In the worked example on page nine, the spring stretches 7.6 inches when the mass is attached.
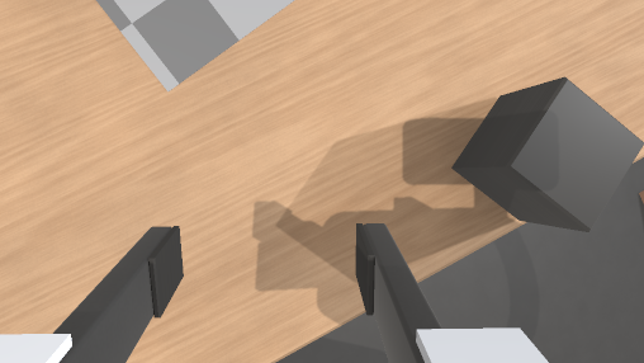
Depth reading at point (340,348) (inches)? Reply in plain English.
Somewhere near 46.4 inches.
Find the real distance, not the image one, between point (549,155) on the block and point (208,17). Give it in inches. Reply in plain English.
Straight line: 6.1 inches.
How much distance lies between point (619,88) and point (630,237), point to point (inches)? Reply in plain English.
I get 54.6 inches.
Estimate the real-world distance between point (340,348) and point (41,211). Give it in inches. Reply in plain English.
~43.7 inches
